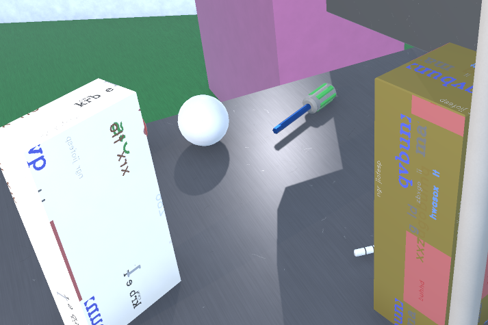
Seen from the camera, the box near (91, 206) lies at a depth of 46.4 centimeters.
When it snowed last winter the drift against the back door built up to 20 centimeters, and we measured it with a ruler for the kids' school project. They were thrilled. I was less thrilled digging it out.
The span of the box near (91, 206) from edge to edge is 9.9 centimeters.
